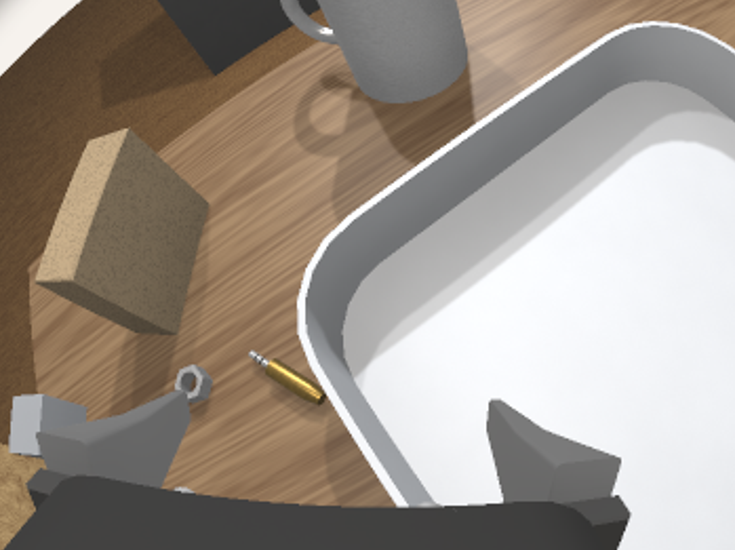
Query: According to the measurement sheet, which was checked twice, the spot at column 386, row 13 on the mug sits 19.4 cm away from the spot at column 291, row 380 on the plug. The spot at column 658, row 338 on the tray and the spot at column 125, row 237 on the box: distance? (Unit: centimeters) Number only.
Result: 26.8
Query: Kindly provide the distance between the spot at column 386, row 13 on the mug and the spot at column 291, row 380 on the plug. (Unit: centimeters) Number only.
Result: 19.4
